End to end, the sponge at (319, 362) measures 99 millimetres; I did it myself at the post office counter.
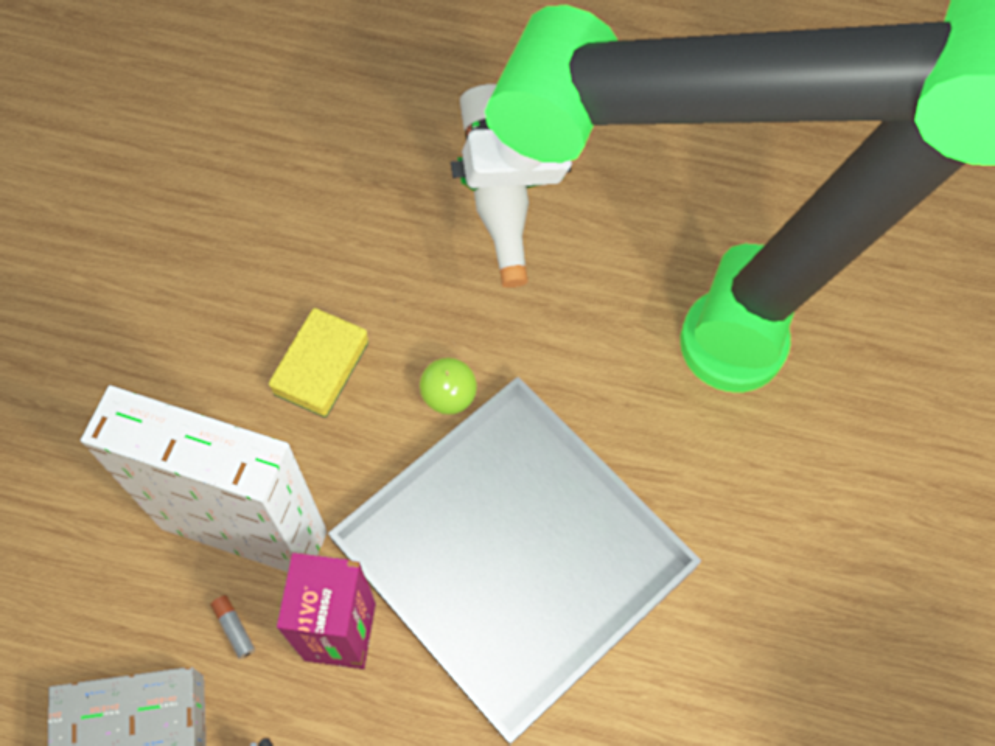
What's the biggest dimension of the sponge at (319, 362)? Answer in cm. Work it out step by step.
True size = 9.9 cm, as given
So the length is 9.9 cm.
